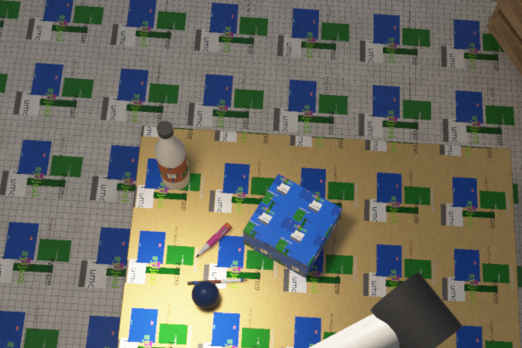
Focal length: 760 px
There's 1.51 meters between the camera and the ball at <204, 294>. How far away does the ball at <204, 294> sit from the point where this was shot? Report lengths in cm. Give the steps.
Depth = 151.0 cm (your figure)
No estimate is needed, so the answer is 151.0 cm.
